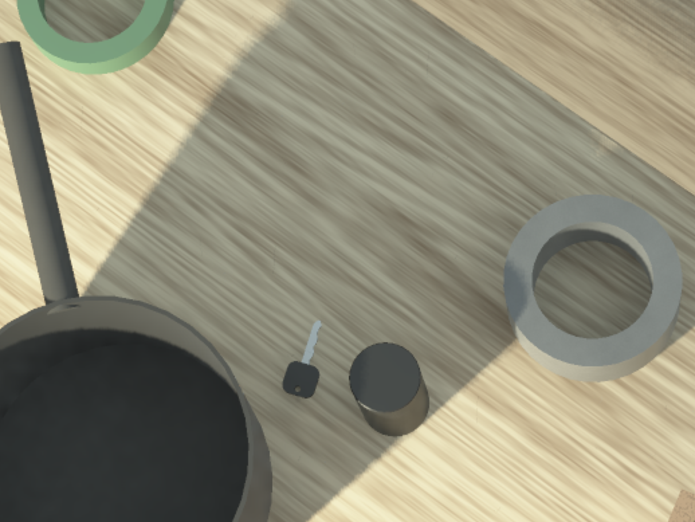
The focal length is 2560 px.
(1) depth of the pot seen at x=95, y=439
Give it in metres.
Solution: 1.67
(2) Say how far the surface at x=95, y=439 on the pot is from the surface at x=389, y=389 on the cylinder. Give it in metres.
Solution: 0.21
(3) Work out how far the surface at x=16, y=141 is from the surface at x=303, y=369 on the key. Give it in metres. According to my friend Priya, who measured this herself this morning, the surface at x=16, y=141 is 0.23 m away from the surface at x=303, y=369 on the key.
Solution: 0.23
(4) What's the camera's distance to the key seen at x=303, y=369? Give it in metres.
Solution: 1.58
